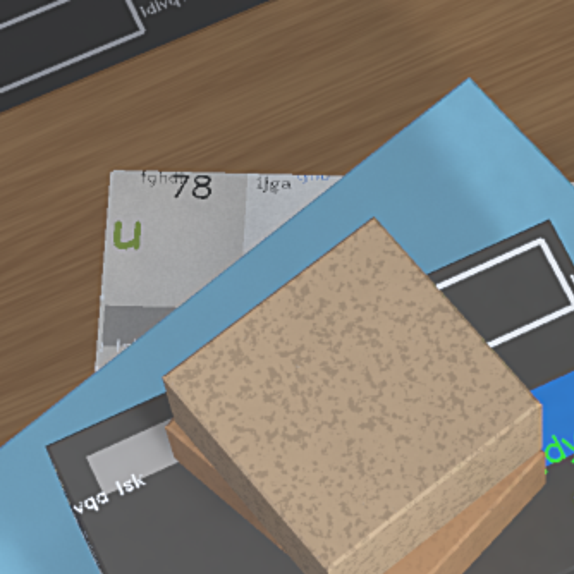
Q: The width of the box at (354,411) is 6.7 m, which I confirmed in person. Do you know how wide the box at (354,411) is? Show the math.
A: 6.7 m can't be right, so I'll go by the picture.
Depth ≈ 79.8 cm
Opposite edges: (241, 499), (467, 322)
Size in the image = √((467 - 241)² + (499 - 322)²) = 287 px
Focal length ≈ 3450 px
Actual size = depth × size in the image / focal length = 79.8 × 287 / 3450 = 6.6 cm
